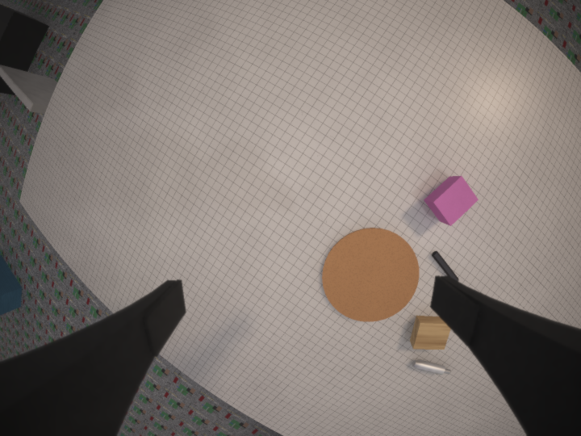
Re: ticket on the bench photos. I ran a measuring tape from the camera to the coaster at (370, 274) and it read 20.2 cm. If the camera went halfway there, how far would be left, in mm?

101 mm

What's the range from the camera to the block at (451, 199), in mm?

Approximately 167 mm

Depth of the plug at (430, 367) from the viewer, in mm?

Approximately 197 mm

